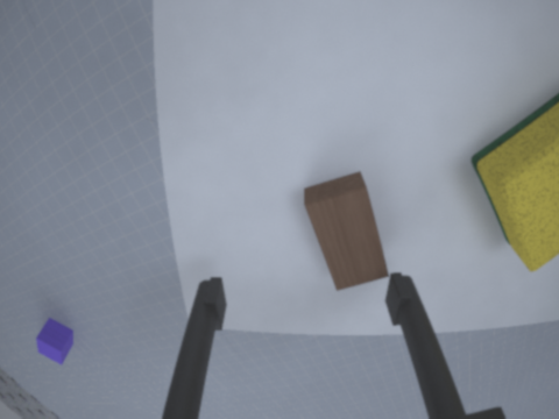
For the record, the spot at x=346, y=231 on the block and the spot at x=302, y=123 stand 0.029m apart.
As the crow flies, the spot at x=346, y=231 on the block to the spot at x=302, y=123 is 0.029m.
